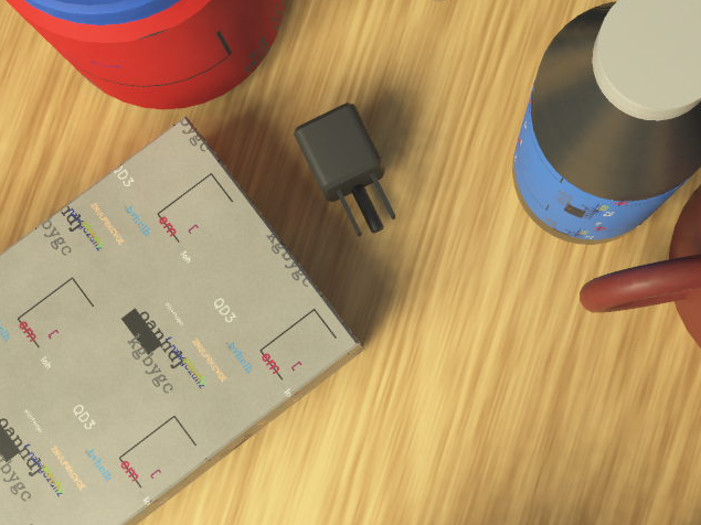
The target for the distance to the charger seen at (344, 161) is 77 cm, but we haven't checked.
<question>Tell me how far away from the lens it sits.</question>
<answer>47.4 cm</answer>
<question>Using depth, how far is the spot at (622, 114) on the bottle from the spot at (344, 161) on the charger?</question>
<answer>14.1 cm</answer>
